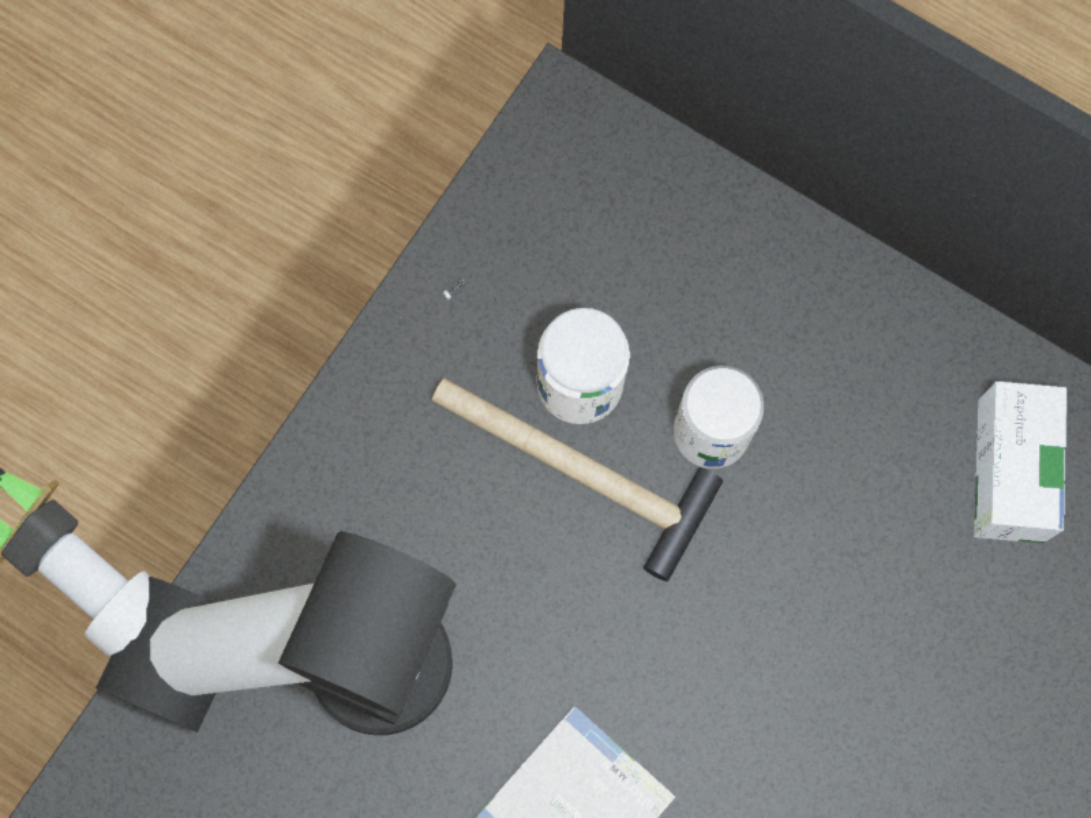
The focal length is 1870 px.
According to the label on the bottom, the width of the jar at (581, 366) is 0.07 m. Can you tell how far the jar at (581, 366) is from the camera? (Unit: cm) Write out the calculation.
True span ≈ 7.0 cm (as stated)
Opposite edges: (537, 366), (626, 366)
Span in the image = 626 − 537 = 89 px
Distance from the camera = focal length × true span / span in the image = 1870 × 7.0 / 89 = 147.1 cm
